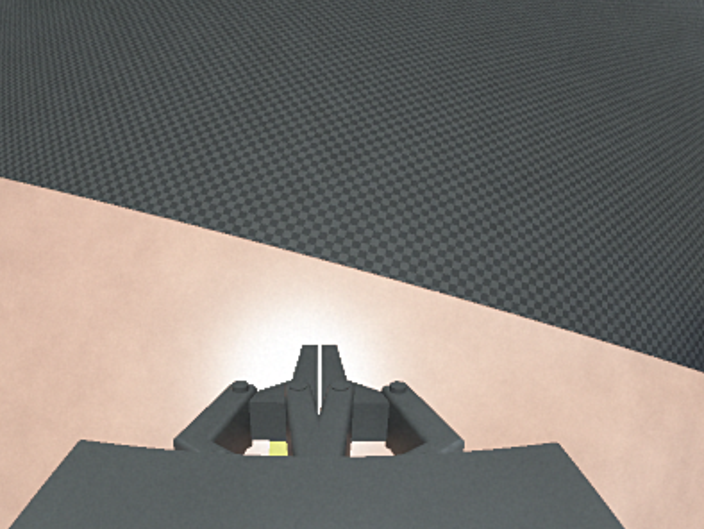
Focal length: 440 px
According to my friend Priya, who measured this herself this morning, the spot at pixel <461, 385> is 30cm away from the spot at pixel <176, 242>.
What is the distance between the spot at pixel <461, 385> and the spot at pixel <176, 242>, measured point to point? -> 30cm
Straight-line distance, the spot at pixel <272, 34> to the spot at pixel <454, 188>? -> about 98.7cm
